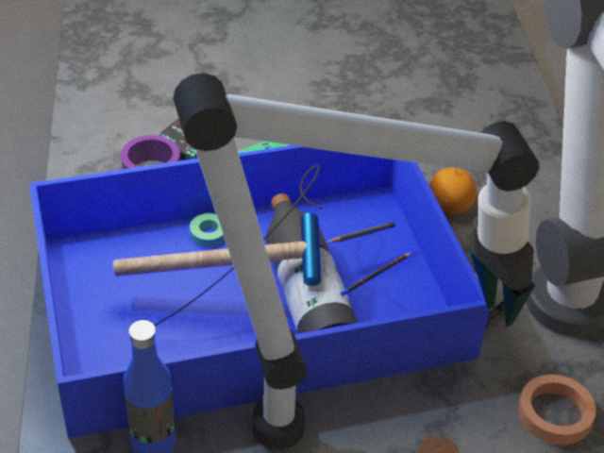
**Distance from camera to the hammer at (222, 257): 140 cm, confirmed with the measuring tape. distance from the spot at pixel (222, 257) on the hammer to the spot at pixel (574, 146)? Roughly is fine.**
45 cm.

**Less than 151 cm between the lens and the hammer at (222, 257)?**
Yep.

